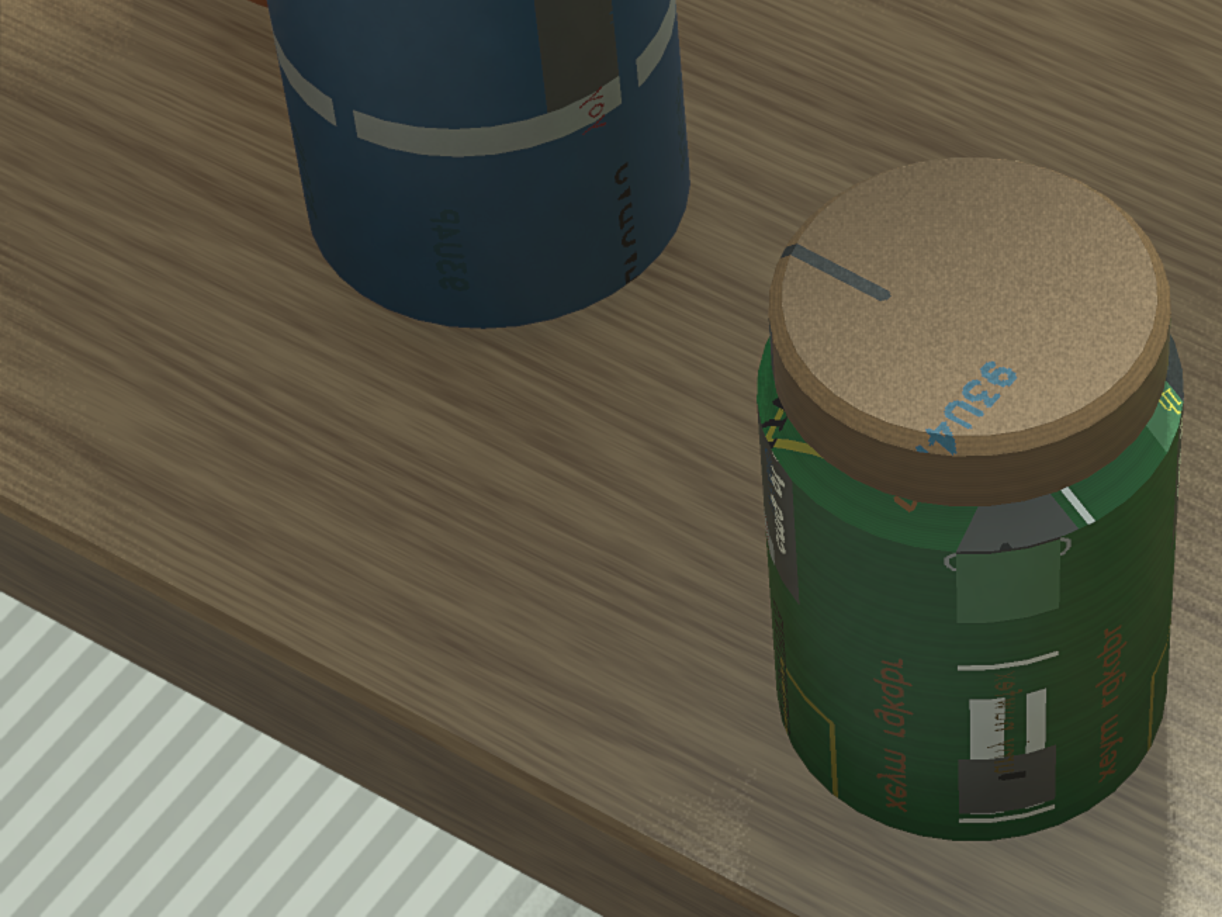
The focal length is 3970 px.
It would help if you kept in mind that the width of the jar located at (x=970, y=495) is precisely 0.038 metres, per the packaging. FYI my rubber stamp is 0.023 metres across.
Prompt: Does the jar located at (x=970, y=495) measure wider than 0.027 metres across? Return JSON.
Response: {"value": true}

